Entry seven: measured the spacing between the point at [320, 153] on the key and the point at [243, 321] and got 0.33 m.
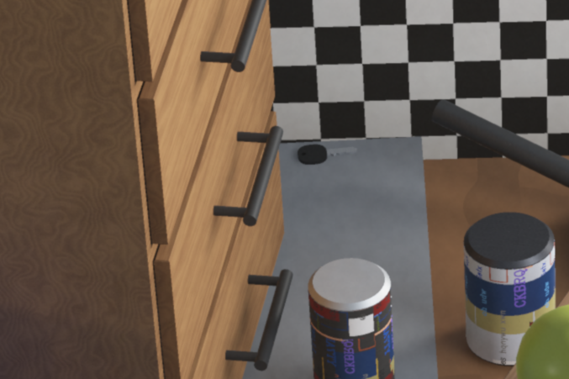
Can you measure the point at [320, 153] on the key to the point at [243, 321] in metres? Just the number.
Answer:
0.33
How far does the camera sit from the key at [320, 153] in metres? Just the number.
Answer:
3.35
